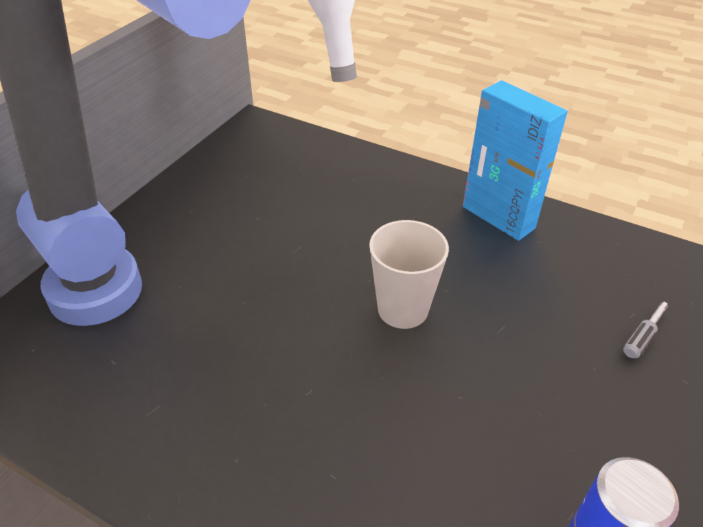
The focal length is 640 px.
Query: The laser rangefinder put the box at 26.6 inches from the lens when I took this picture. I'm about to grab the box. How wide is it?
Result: approx. 3.4 inches
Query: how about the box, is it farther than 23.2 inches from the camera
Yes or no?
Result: yes
